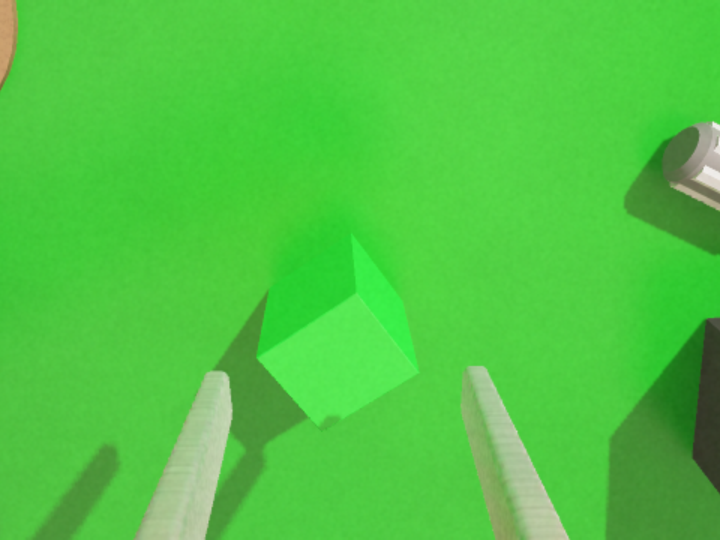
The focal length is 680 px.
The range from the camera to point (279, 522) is 0.347 metres.
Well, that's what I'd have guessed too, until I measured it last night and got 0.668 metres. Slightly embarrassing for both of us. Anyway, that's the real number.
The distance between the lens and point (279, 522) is 0.668 metres.
